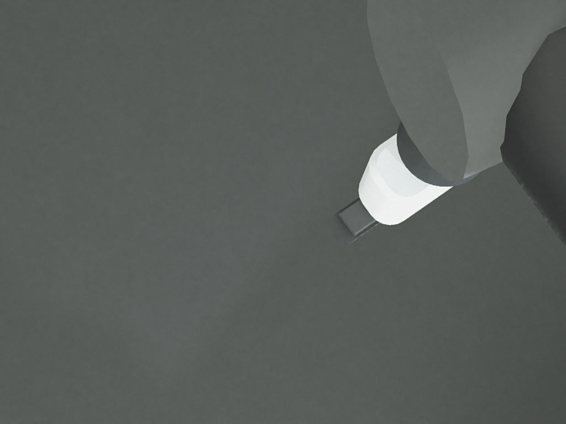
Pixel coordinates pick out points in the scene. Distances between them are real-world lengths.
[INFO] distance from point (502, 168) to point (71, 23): 32.1 in
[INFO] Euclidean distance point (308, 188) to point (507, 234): 13.7 in
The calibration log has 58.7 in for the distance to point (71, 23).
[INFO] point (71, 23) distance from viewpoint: 58.7 in
